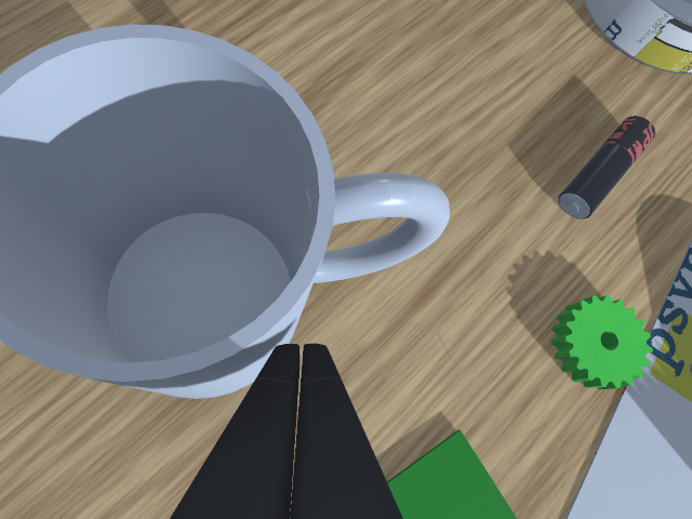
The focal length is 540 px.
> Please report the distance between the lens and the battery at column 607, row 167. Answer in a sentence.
The depth of the battery at column 607, row 167 is 8.4 in.
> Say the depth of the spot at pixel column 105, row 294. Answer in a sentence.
The camera depth at the spot at pixel column 105, row 294 is 7 in.
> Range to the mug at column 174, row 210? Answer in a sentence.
The z-distance from the camera to the mug at column 174, row 210 is 7.3 in.
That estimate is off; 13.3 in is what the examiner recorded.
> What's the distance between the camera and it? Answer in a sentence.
The range from the camera to the mug at column 174, row 210 is 13.3 in.
